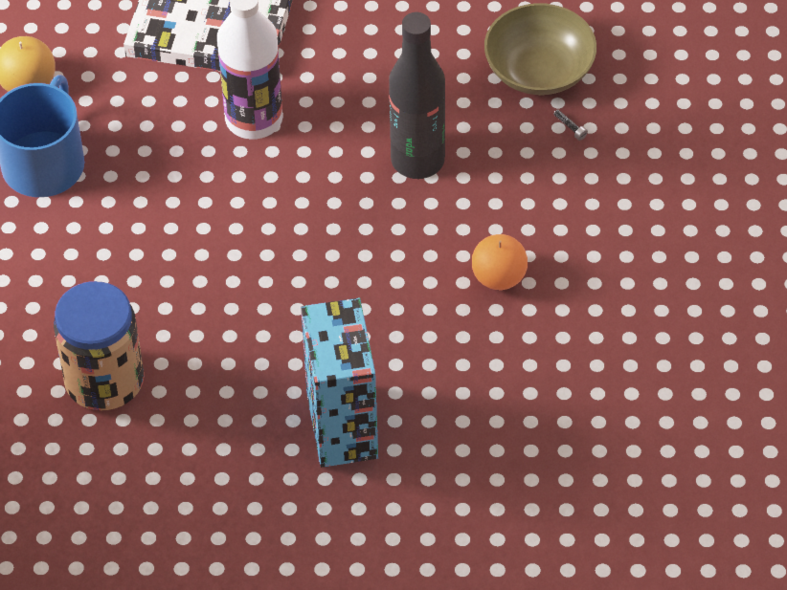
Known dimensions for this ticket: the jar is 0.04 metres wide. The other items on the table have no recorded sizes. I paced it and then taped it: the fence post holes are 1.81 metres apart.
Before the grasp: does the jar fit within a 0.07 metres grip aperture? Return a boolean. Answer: True
